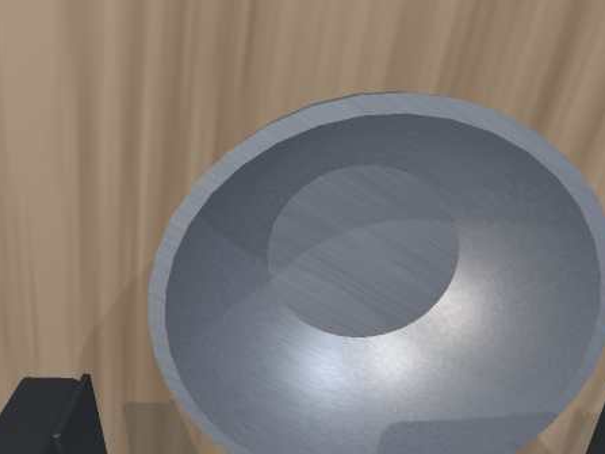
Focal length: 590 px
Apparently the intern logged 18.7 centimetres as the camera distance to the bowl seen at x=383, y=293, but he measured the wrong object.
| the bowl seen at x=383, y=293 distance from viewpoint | 13.5 centimetres. |
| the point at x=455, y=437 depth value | 12.4 centimetres. |
